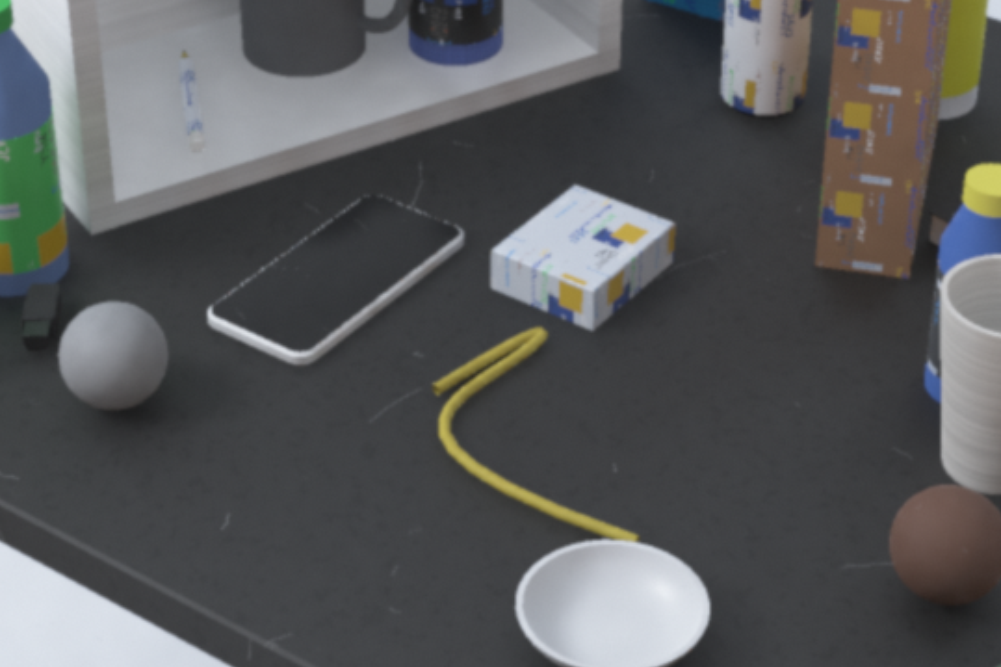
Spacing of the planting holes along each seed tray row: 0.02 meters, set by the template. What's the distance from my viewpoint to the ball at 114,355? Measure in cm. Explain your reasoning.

True size ≈ 5.4 cm
Edge pixels: (60, 356), (166, 356)
Apparent size = 166 − 60 = 106 px
Focal length ≈ 2510 px
Distance from the camera = focal length × true size / apparent size = 2510 × 5.4 / 106 = 127.9 cm
